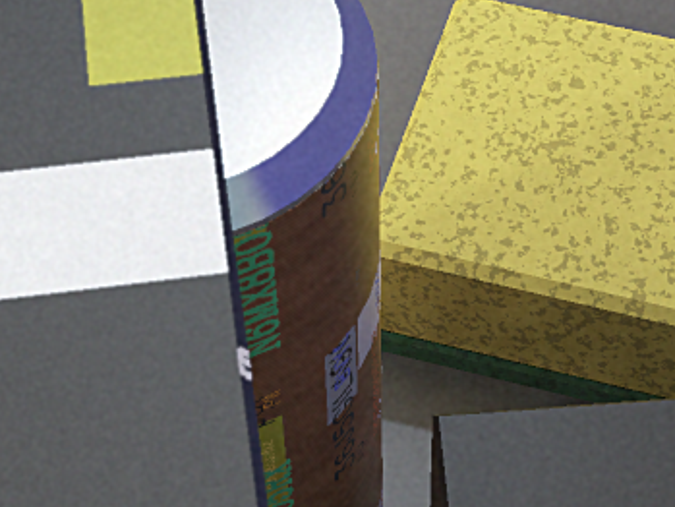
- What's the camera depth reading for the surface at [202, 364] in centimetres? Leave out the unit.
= 14.7
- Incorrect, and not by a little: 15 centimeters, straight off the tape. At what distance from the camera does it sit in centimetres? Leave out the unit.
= 15
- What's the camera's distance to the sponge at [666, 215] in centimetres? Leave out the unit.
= 34.9
